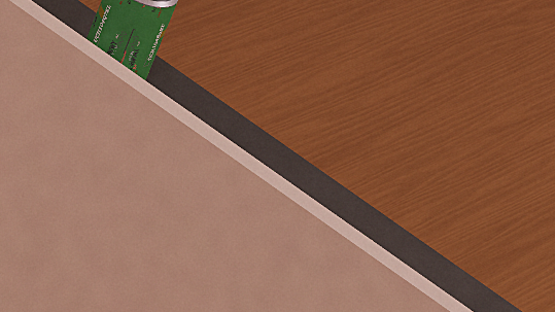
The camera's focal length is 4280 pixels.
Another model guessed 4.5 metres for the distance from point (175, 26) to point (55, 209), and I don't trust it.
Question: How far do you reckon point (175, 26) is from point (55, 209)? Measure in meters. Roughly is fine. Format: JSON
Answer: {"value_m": 2.7}

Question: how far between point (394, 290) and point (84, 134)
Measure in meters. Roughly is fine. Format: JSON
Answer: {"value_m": 0.3}

